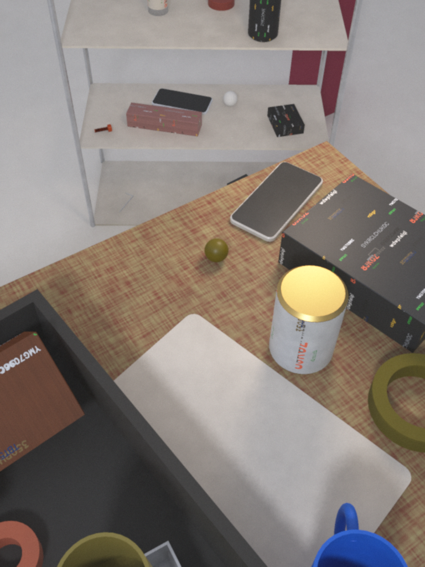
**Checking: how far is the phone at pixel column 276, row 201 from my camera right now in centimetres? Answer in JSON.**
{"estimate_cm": 89.8}

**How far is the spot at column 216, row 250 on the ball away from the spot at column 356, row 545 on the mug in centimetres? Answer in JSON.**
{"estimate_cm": 39.5}

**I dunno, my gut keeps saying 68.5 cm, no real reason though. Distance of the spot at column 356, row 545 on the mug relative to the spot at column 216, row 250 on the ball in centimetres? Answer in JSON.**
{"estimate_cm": 39.5}

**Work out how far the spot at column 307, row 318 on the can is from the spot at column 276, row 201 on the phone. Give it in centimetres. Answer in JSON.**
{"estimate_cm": 28.6}

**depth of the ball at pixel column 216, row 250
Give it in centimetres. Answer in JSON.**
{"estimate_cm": 81.7}

